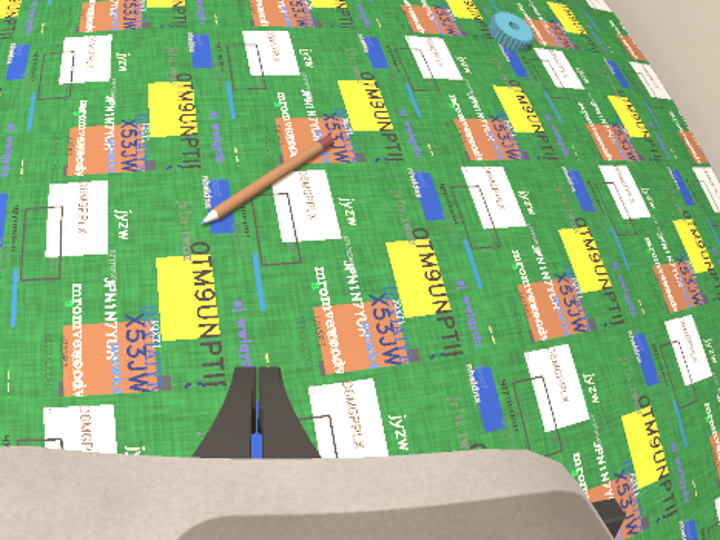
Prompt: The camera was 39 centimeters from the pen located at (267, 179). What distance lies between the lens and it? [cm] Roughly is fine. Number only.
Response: 39

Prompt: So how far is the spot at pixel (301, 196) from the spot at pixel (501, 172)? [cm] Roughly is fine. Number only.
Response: 18

